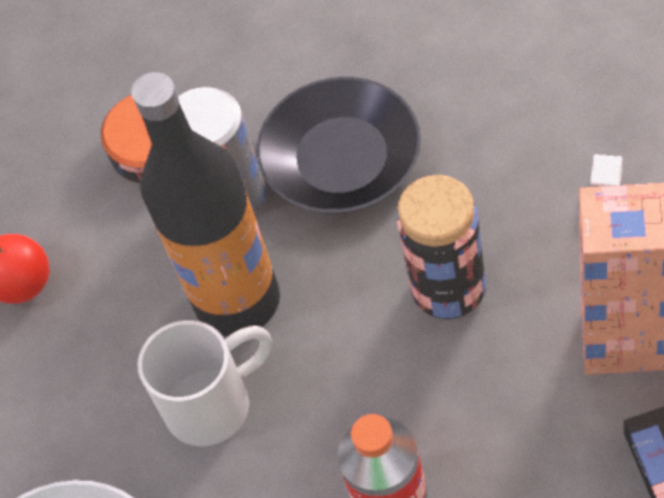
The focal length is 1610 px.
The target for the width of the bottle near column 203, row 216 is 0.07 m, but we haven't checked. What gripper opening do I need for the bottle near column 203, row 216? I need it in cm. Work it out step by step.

Depth ≈ 123.4 cm
Endpoints: (154, 221), (241, 184)
Size in the image = √((241 - 154)² + (221 - 184)²) = 95 px
True size = depth × size in the image / focal length = 123.4 × 95 / 1610 = 7.3 cm
